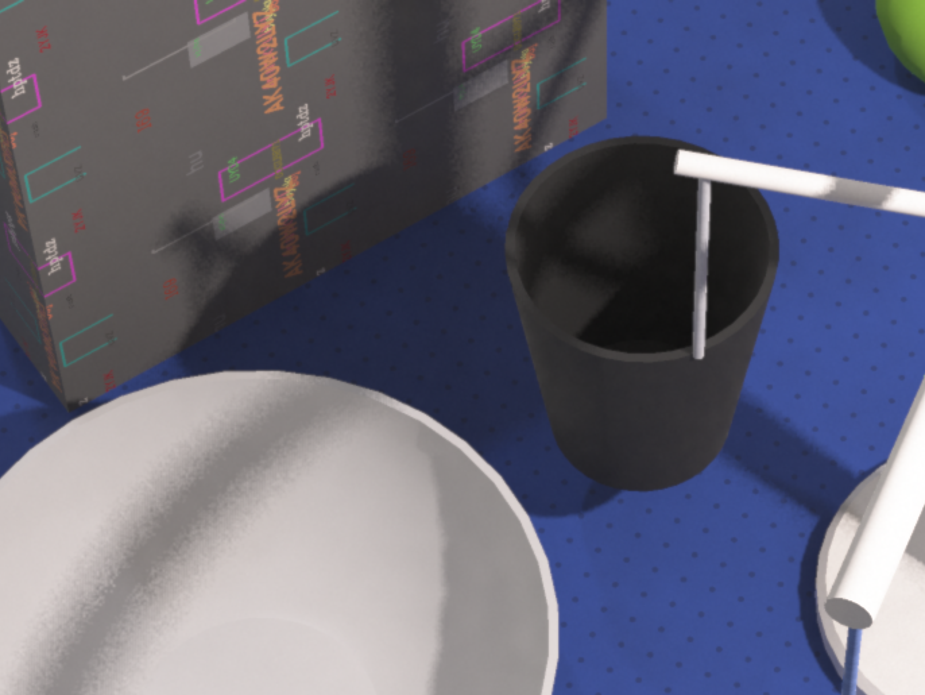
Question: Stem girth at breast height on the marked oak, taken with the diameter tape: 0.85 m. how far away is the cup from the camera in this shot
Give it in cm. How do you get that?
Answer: Actual span ≈ 7.9 cm
Opposite edges: (529, 343), (775, 274)
Span in pixels = √((775 - 529)² + (343 - 274)²) = 255 px
Focal length ≈ 4080 px
Depth = focal length × actual span / span in pixels = 4080 × 7.9 / 255 = 126.4 cm
